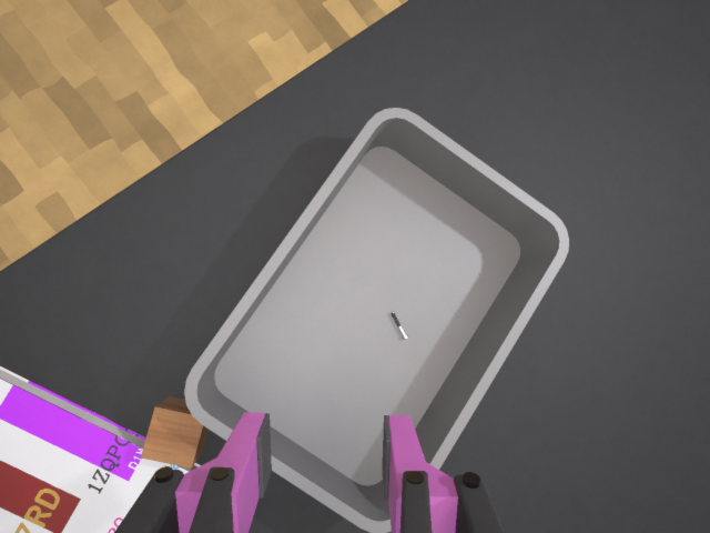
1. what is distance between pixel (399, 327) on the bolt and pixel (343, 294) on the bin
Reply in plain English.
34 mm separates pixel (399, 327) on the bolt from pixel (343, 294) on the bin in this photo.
34 mm, as you mentioned.
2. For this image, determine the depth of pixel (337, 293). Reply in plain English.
Depth: 232 mm.
